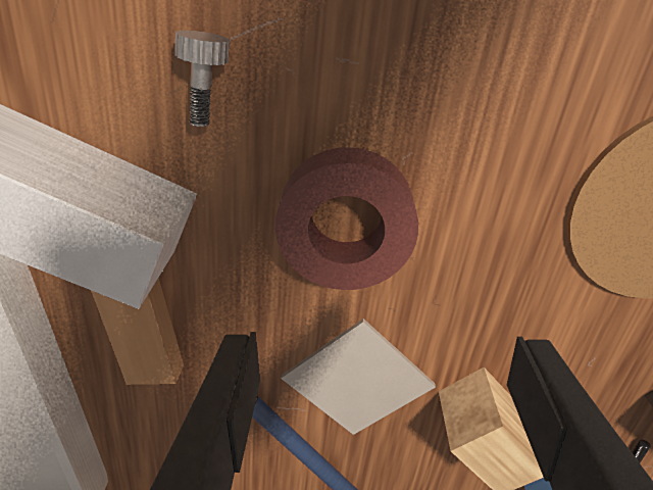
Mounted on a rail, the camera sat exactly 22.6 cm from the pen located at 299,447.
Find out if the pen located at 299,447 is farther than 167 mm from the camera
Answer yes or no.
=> yes
